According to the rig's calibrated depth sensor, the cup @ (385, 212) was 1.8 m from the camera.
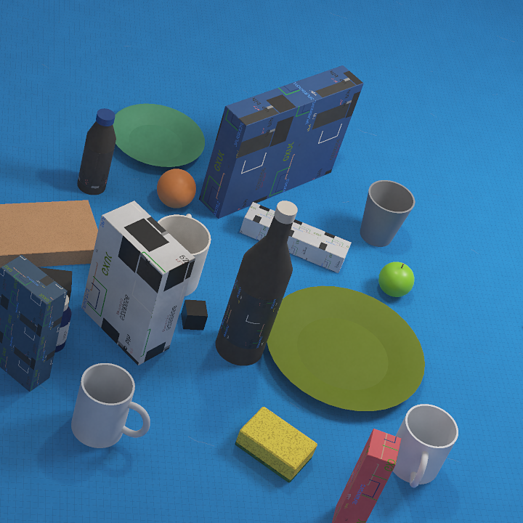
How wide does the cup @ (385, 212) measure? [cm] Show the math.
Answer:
Depth ≈ 180.0 cm (from the question)
Endpoints: (366, 202), (401, 224)
Span in pixels = √((401 − 366)² + (224 − 202)²) = 41 px
Focal length ≈ 1350 px
Real span = depth × span in pixels / focal length = 180.0 × 41 / 1350 = 5.5 cm
